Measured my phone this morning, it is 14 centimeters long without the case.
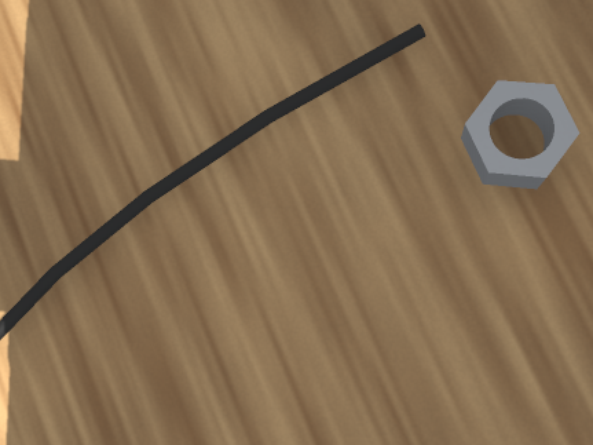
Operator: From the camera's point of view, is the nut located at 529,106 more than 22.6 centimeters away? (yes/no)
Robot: no
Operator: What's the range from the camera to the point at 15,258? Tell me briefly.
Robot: Estimated at 16.8 centimeters.
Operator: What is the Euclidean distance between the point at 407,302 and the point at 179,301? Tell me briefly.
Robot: 5 centimeters
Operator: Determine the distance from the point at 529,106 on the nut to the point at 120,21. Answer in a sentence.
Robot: The distance is about 9.5 centimeters.
